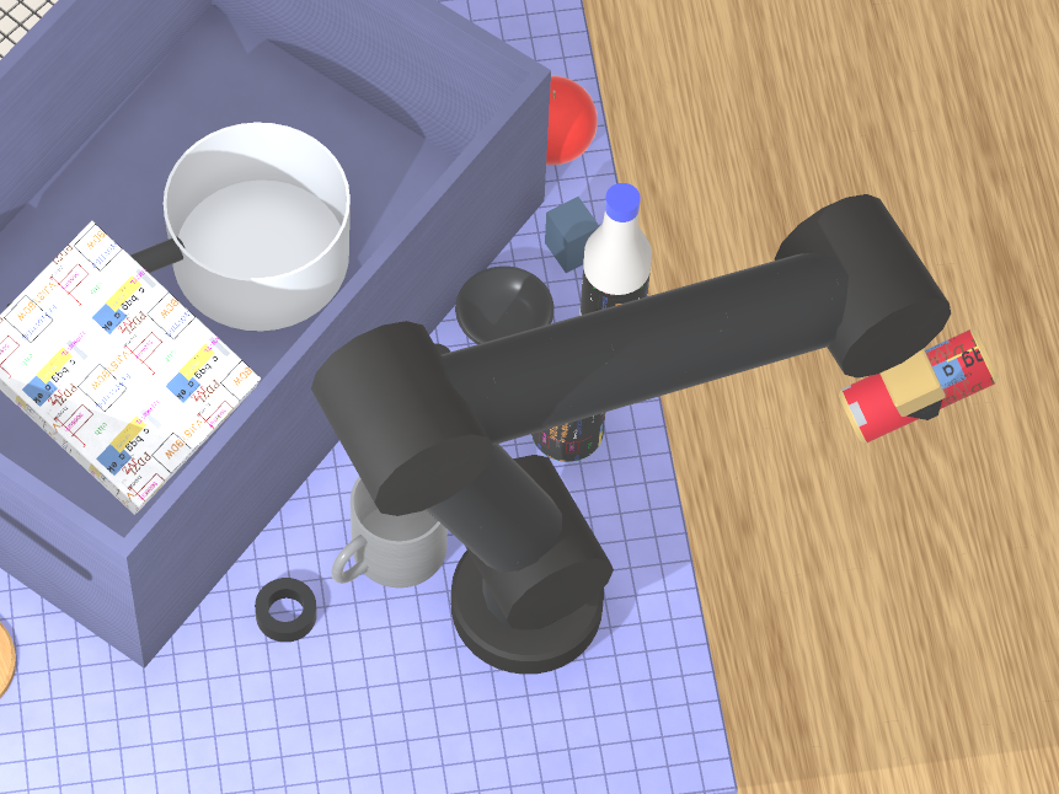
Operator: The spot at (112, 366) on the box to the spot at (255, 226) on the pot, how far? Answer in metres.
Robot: 0.29 meters.
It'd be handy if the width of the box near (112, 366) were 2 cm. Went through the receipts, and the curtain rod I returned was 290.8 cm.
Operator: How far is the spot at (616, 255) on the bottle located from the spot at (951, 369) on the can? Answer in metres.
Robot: 0.31 meters.
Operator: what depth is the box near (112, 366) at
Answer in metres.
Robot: 3.16 meters.
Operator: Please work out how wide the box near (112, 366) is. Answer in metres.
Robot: 0.2 meters.
